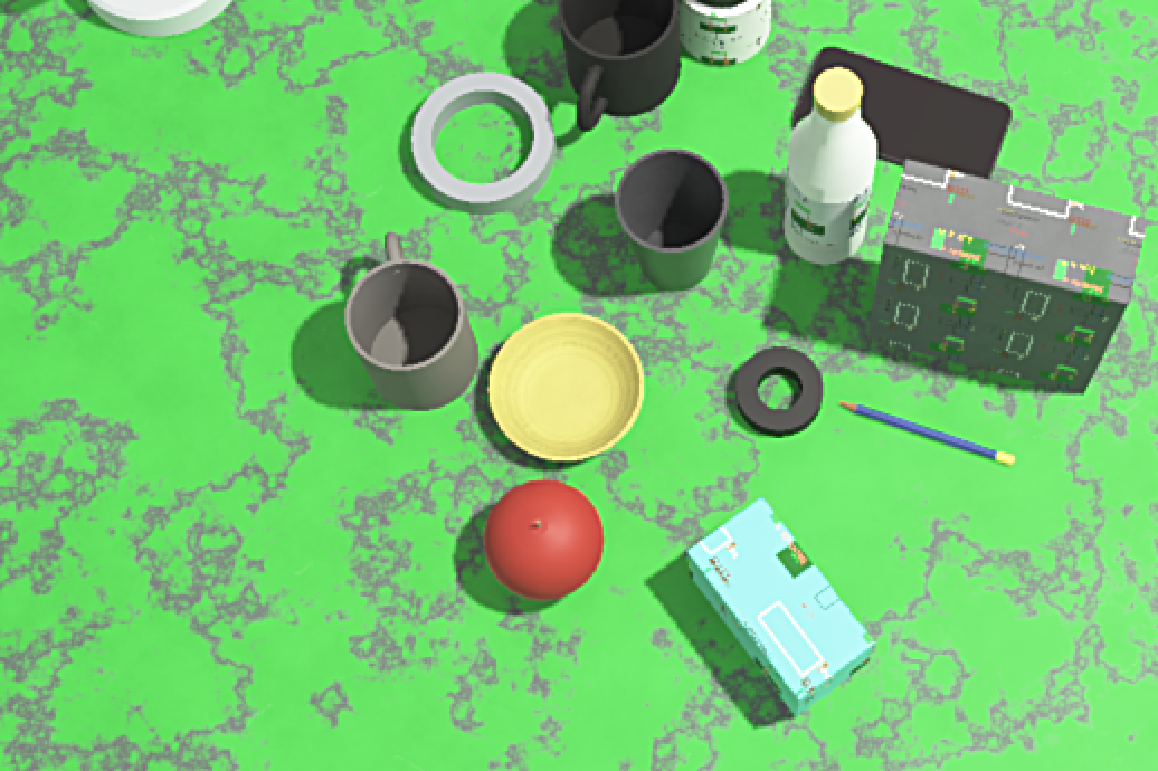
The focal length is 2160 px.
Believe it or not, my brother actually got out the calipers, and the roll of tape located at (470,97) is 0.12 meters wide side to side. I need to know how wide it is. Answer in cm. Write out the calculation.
True size ~ 12.0 cm (given)
Answer: 12.0 cm
